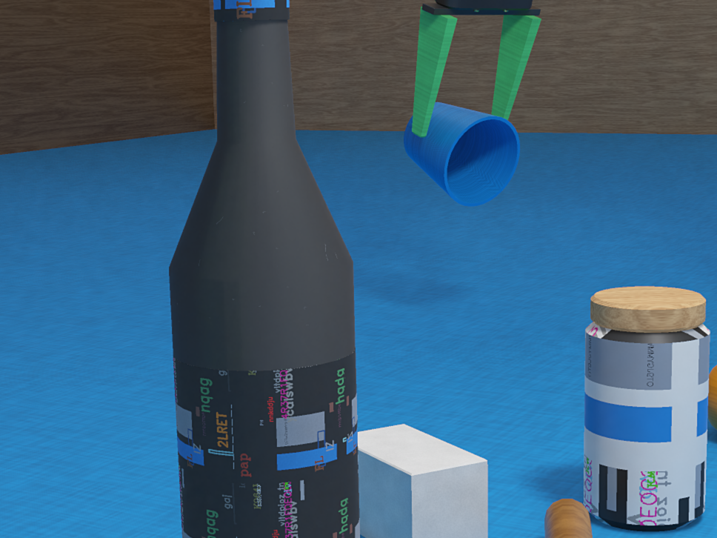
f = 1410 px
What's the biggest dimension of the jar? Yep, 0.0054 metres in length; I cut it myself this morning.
It looks closer to 0.137 metres, so I'd double-check that 0.0054 metres.

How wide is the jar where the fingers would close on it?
0.067 metres

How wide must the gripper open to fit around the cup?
0.097 metres

